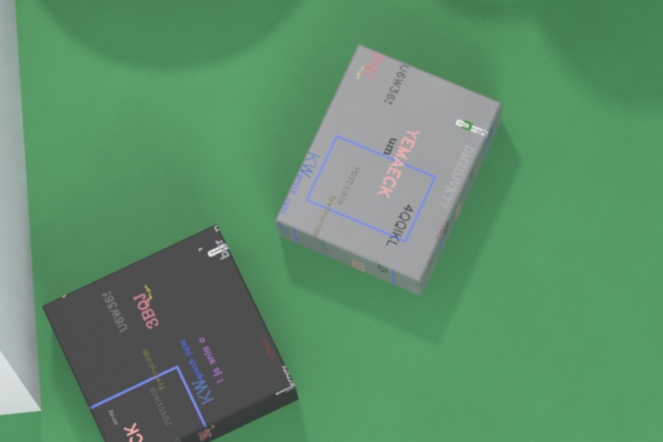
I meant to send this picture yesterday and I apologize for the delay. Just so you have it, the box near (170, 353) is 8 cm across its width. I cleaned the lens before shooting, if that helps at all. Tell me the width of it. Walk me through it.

Physical span = 8.0 cm (from the question)
No estimate is needed, so the answer is 8.0 cm.
